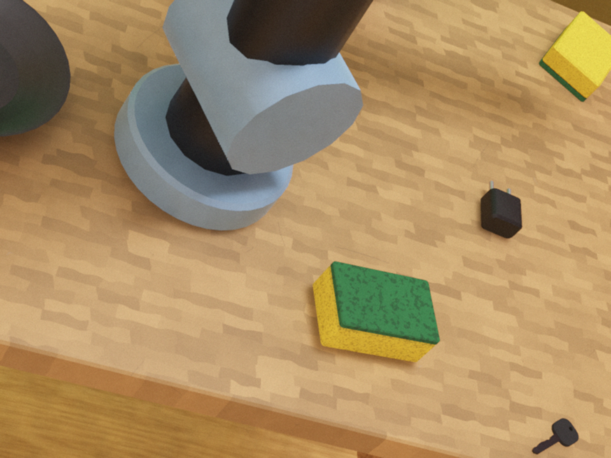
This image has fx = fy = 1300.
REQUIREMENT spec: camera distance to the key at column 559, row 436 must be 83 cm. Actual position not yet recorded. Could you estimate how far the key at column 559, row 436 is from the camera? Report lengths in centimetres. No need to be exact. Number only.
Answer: 106
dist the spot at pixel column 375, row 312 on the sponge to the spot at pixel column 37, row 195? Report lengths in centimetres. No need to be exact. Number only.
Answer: 27
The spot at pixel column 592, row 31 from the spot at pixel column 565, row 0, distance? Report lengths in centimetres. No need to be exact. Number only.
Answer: 123
